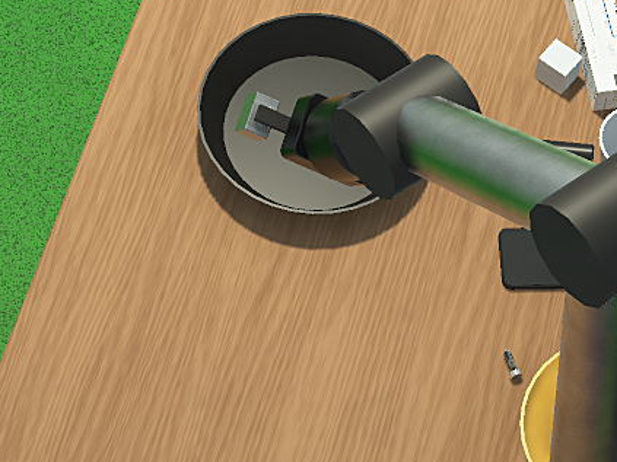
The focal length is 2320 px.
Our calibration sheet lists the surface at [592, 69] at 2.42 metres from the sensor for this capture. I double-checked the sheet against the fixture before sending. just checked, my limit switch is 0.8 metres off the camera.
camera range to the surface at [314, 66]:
2.45 metres
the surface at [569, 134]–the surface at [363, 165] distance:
0.67 metres
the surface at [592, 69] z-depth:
2.42 metres
